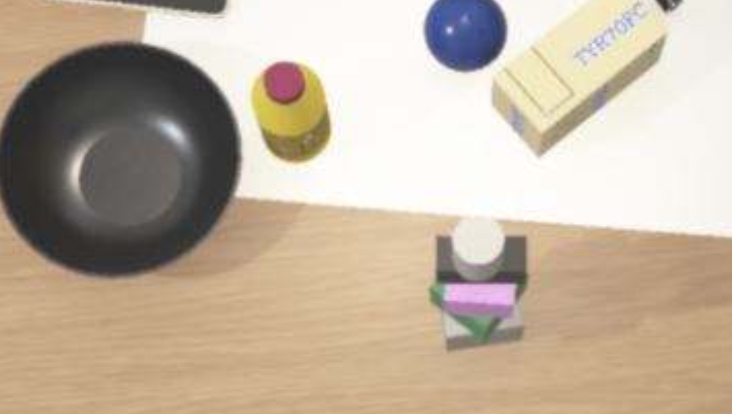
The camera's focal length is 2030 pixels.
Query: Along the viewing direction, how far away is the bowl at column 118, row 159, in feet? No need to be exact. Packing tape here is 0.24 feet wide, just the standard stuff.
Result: I'd say 5 feet.
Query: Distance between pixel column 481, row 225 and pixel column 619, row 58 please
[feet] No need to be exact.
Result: Just about 1 foot.
